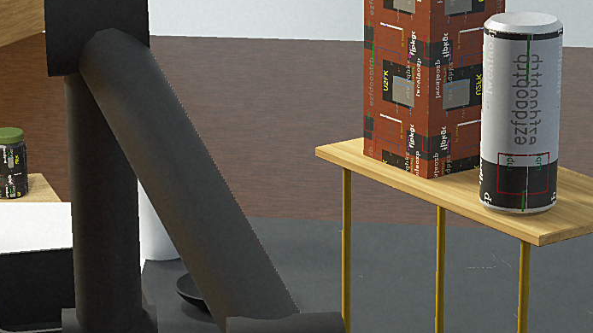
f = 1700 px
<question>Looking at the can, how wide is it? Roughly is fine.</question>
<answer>roughly 2 inches</answer>
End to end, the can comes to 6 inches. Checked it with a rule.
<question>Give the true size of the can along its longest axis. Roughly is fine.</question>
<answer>I'll go with the given 6 inches.</answer>
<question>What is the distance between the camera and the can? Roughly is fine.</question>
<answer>It's 49 inches away.</answer>
